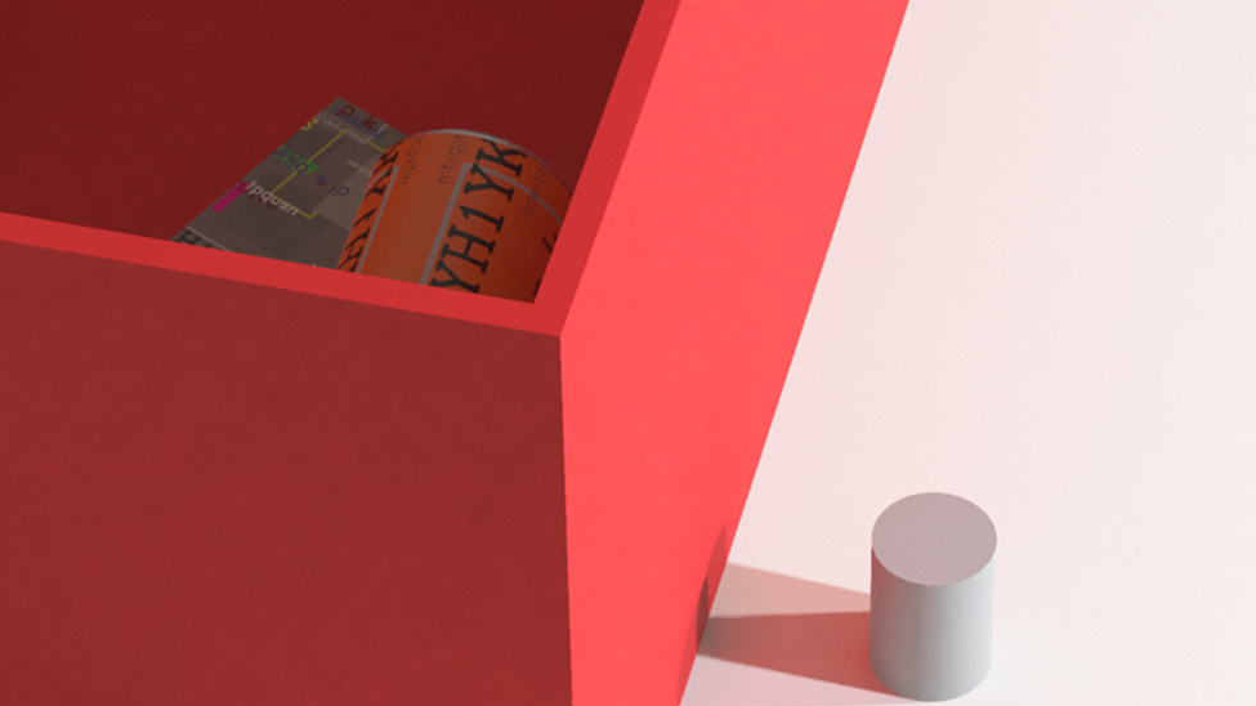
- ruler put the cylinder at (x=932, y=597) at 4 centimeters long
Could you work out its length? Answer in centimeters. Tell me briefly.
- The true length of the cylinder at (x=932, y=597), not its pixel size, is 4 centimeters.
